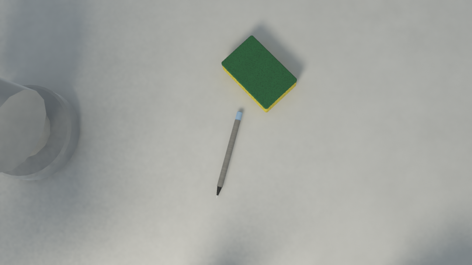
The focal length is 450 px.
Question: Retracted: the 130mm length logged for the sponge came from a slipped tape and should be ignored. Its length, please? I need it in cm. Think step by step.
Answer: Distance from the camera ≈ 63.2 cm
Endpoints: (235, 49), (283, 97)
Size in the image = √((283 − 235)² + (97 − 49)²) = 68 px
Real size = distance from the camera × size in the image / focal length = 63.2 × 68 / 450 = 9.6 cm
